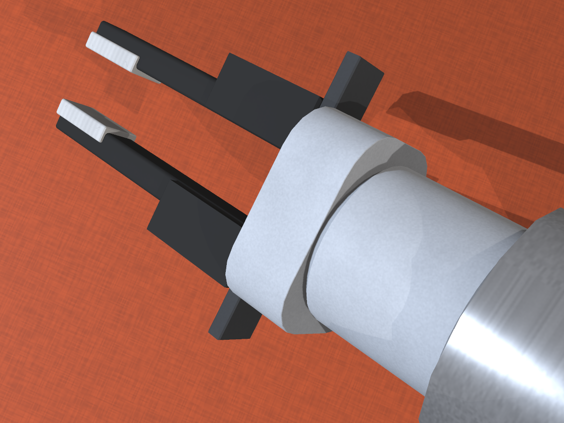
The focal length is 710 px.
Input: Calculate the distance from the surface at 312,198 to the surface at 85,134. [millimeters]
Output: It's about 129 mm.
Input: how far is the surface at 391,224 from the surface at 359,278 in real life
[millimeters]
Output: Approximately 18 mm.
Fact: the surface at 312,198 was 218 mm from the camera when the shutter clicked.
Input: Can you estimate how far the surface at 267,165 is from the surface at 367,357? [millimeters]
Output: 137 mm
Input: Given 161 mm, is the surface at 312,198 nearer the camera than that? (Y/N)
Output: N.
